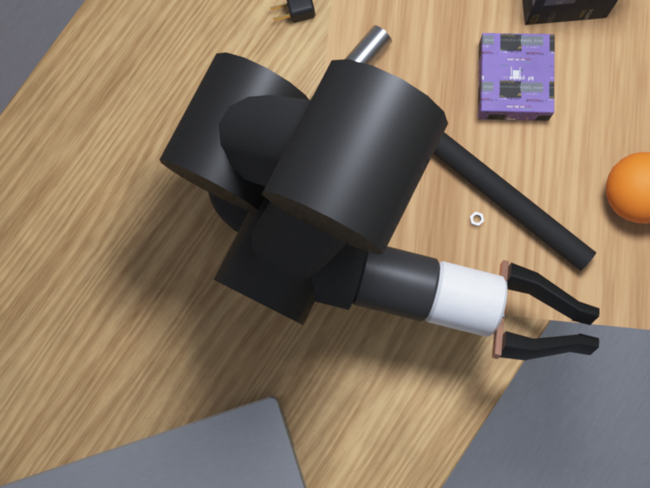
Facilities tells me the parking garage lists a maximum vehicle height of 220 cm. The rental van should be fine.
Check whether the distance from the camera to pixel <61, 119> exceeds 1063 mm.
Nope.
